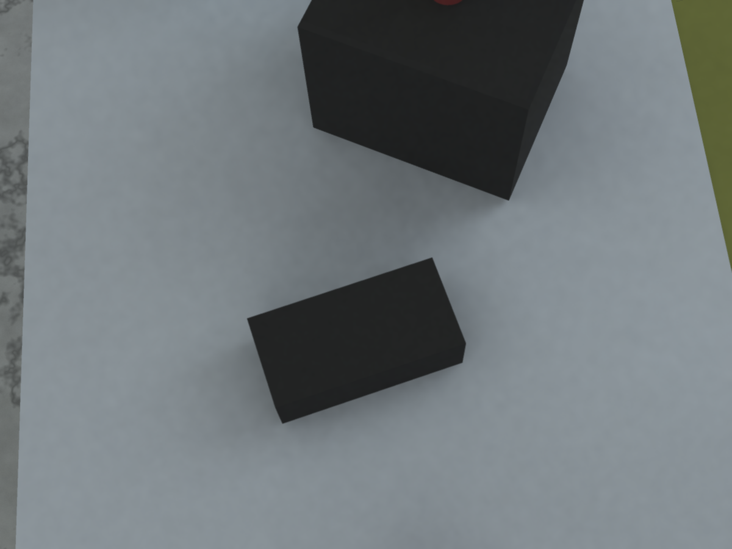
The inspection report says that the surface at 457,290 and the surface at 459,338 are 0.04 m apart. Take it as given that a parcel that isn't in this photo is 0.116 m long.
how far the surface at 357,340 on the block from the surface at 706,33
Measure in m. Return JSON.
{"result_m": 0.227}
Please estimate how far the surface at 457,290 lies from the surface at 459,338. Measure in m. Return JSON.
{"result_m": 0.04}
